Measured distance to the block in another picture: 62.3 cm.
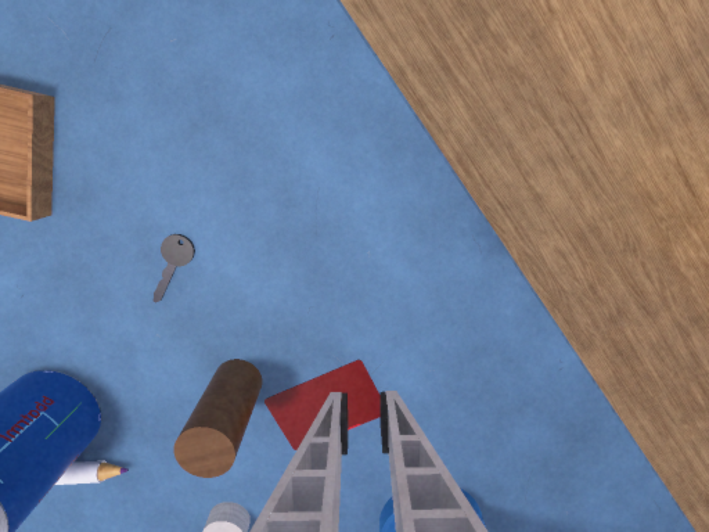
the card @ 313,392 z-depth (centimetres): 35.8
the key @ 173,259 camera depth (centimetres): 32.3
